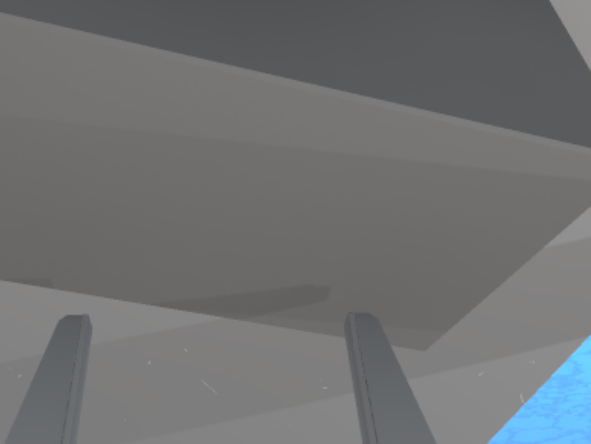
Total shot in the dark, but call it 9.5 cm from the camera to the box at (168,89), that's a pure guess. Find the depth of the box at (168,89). approx. 9.4 cm
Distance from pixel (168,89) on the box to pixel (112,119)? approx. 1.2 cm
